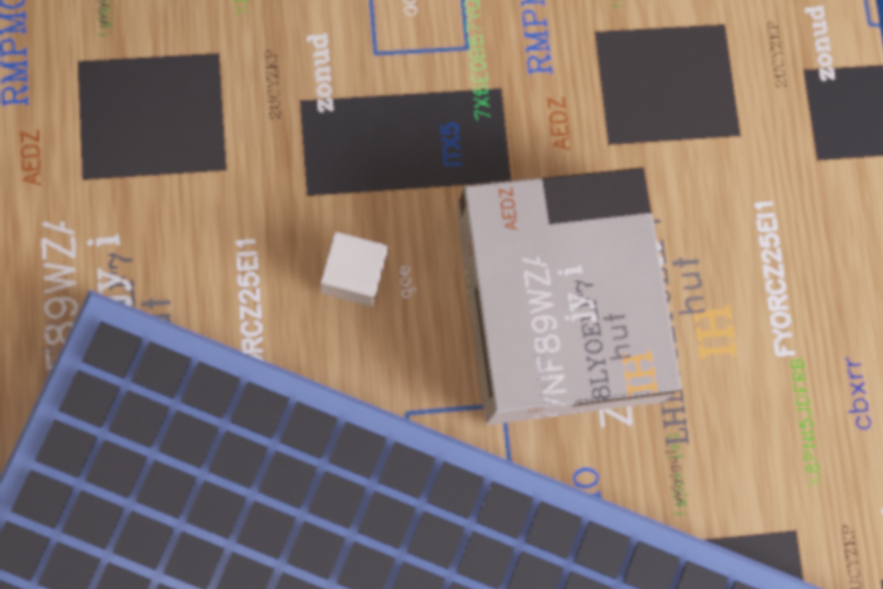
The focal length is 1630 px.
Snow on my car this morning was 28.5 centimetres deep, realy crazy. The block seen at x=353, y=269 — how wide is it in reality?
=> 1.9 centimetres
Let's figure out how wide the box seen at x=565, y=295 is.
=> 7 centimetres
